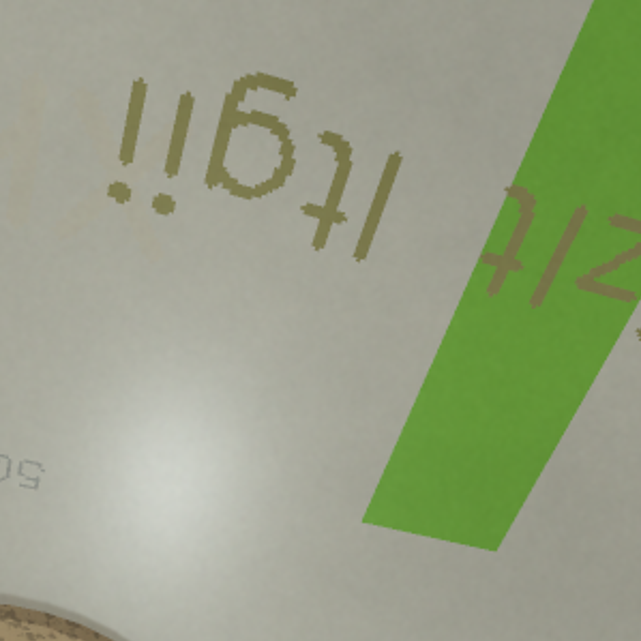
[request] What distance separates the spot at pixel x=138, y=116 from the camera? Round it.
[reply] ~16 cm
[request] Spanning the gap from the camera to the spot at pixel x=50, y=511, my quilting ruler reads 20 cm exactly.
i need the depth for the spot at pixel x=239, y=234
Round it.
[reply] ~17 cm
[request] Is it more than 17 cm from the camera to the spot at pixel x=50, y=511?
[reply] Yes
